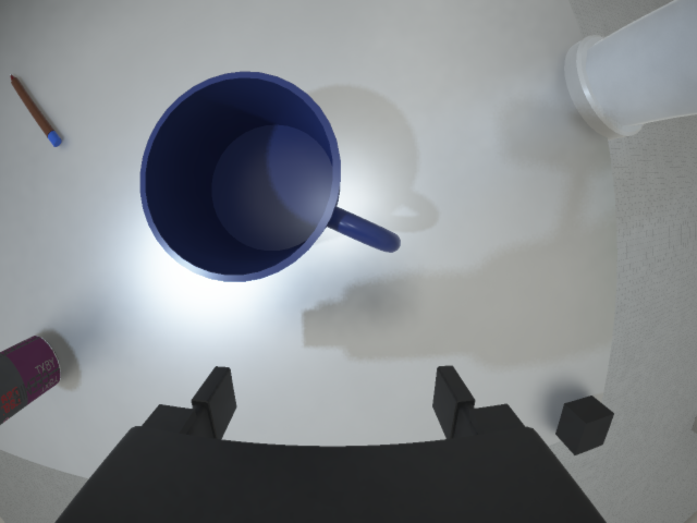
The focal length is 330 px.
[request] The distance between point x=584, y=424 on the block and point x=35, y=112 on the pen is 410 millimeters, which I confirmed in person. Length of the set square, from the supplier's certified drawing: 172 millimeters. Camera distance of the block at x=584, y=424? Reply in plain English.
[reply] Measured from the camera, the block at x=584, y=424 is 155 millimeters away.
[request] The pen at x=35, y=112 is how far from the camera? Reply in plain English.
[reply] Seen from the camera, the pen at x=35, y=112 lies at a depth of 133 millimeters.
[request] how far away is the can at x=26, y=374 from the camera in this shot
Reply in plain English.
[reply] The camera sees the can at x=26, y=374 at a depth of 131 millimeters.
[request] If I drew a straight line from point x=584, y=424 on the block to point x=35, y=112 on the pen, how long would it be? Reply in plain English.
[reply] Measured in 3D, the distance from point x=584, y=424 on the block to point x=35, y=112 on the pen is 410 millimeters.
